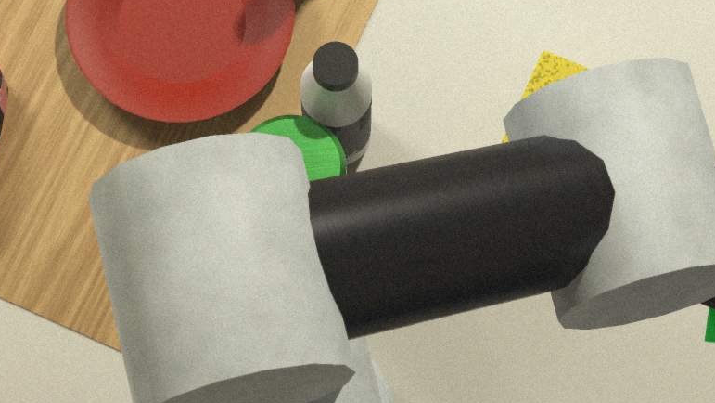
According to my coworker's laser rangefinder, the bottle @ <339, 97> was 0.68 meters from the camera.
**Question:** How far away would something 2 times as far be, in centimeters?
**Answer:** 136 centimetres

